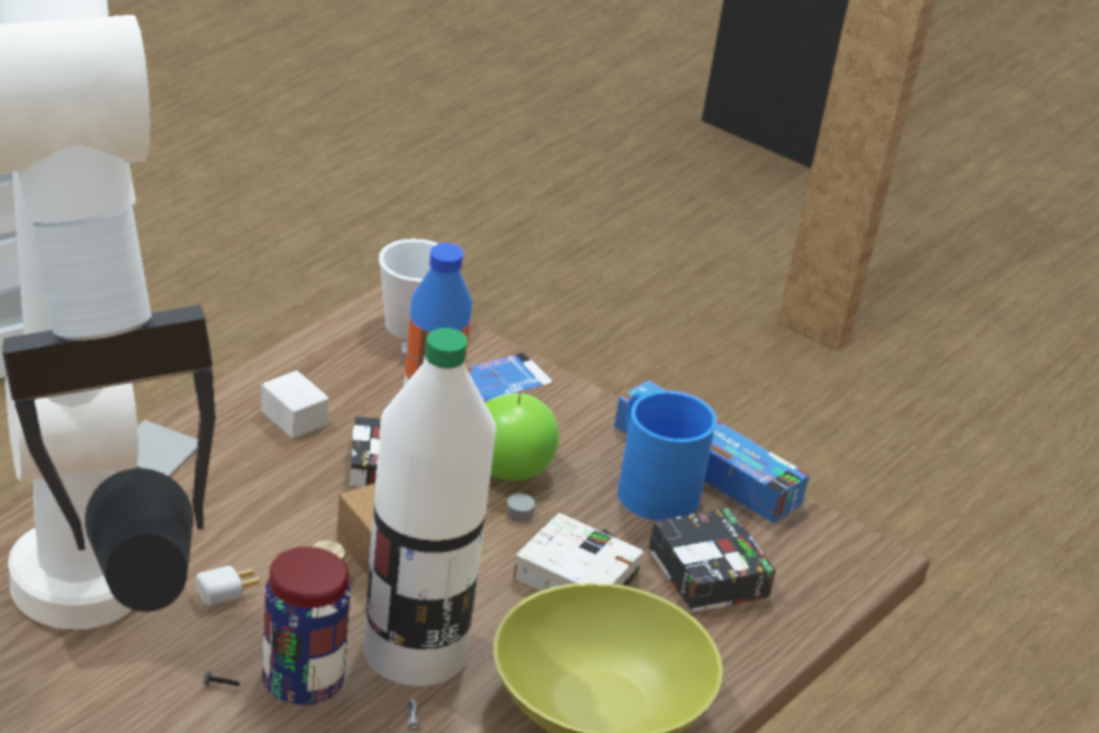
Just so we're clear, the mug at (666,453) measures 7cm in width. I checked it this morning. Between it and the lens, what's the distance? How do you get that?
True span = 7.0 cm (your figure)
Opposite edges: (625, 448), (705, 464)
Apparent span = √((705 - 625)² + (464 - 448)²) = 82 px
Focal length ≈ 2190 px
Depth = focal length × true span / apparent span = 2190 × 7.0 / 82 = 187.0 cm
